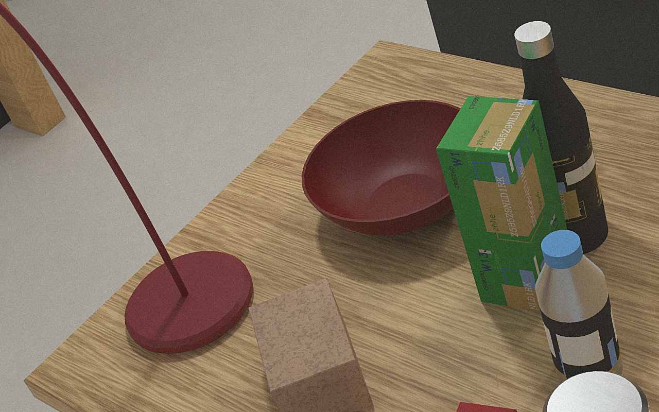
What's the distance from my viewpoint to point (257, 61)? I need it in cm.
286.9 cm
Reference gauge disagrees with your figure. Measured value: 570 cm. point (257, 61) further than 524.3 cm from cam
Yes
